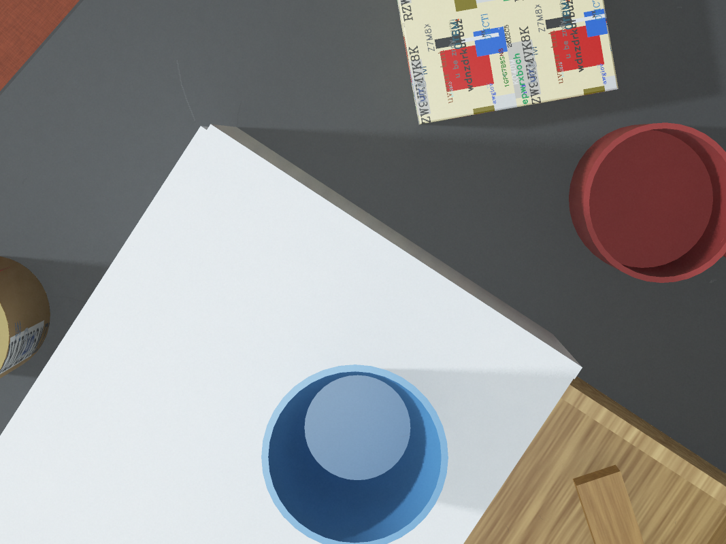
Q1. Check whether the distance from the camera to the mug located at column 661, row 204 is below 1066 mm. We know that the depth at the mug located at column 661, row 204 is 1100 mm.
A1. No

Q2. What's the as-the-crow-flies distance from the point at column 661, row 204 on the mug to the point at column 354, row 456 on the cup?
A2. The vector from the point at column 661, row 204 on the mug to the point at column 354, row 456 on the cup has a length of 275 mm.

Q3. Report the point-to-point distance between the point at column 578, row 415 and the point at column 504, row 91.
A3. A straight line from the point at column 578, row 415 to the point at column 504, row 91 would be 201 mm long.

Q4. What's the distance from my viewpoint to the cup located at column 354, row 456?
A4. The camera is separated from the cup located at column 354, row 456 by 945 mm.

